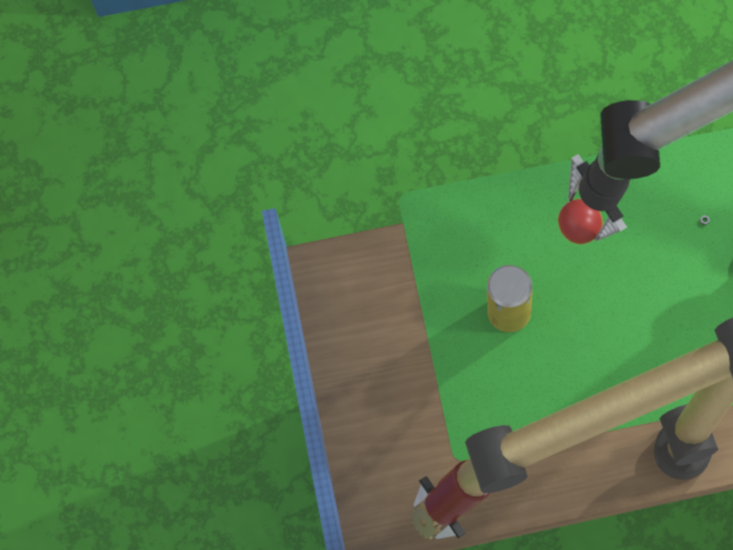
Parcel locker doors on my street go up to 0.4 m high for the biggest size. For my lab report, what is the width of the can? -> 0.06 m
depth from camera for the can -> 2.64 m
